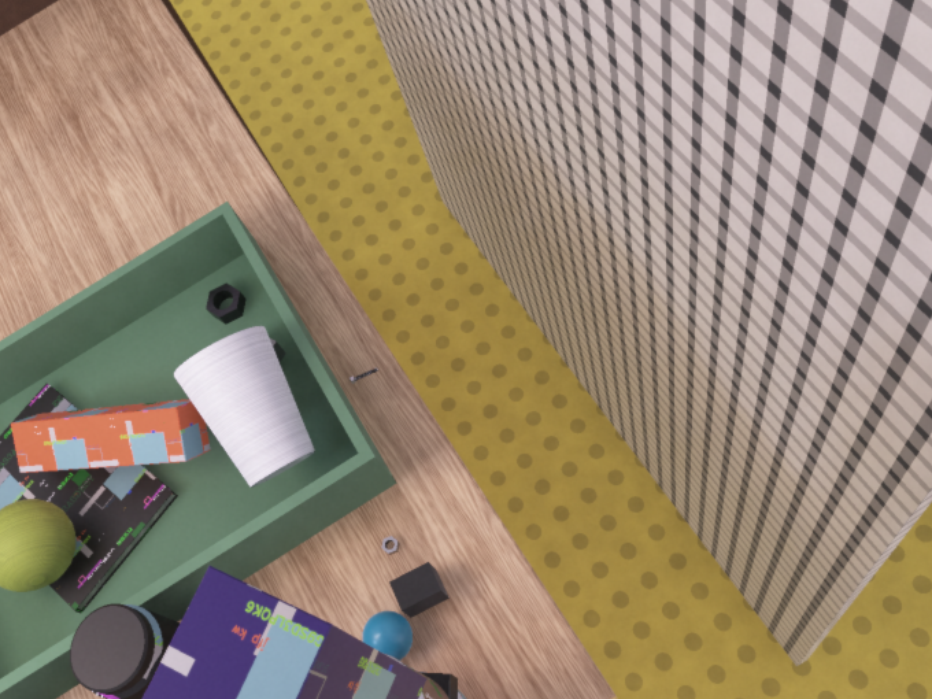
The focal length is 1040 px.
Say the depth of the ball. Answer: about 0.8 meters
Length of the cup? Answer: about 0.12 meters
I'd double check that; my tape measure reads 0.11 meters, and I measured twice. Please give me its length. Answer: 0.11 meters
